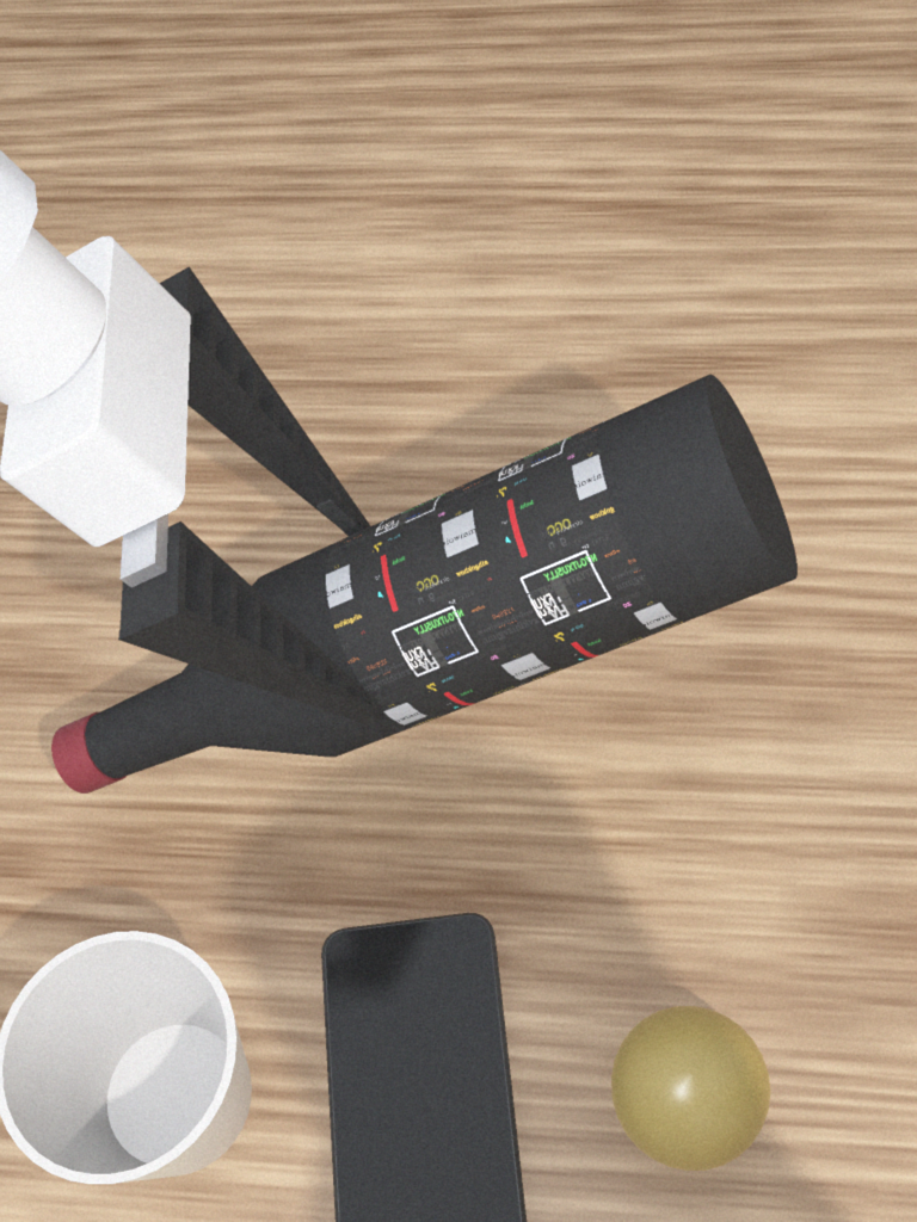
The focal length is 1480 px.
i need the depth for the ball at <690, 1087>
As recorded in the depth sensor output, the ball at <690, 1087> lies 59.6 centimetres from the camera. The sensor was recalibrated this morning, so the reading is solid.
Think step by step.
Depth = 59.6 cm (from the question)
Answer: 59.6 cm
